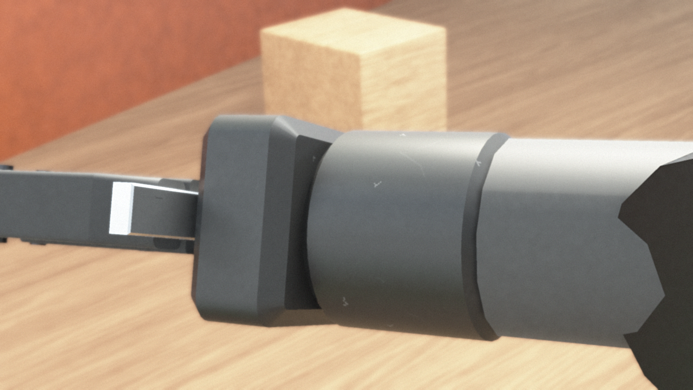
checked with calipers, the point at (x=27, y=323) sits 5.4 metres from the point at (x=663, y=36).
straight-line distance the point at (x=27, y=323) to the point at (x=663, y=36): 5.4 metres
